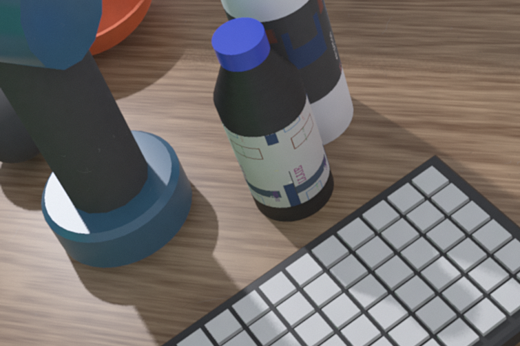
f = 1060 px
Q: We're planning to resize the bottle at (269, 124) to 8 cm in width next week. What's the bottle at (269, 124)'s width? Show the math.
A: Distance ≈ 61.6 cm
Opposite edges: (226, 133), (309, 105)
Size in the image = sqrt((309 - 226)^2 + (133 - 105)^2) = 88 px
Physical size = distance * size in the image / focal length = 61.6 * 88 / 1060 = 5.1 cm
